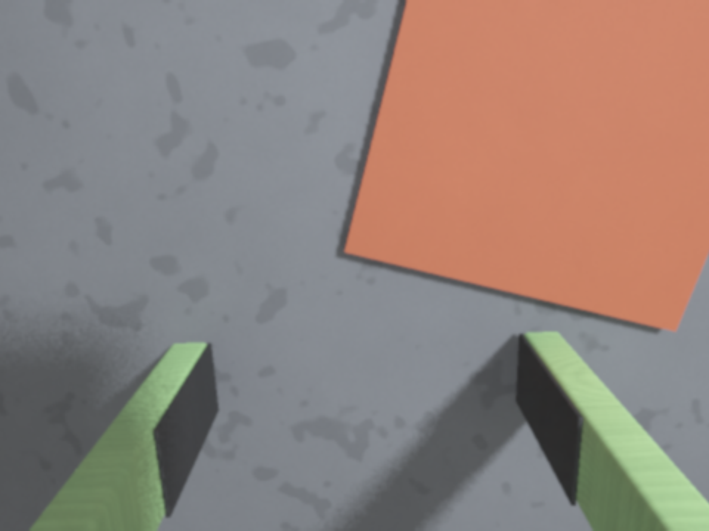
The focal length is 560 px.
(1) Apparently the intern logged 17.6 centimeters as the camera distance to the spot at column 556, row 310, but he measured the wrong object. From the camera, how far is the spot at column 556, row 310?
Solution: 12.8 centimeters.
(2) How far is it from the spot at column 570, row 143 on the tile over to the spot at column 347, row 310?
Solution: 5.9 centimeters.
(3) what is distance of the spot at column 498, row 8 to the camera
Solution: 10.8 centimeters.
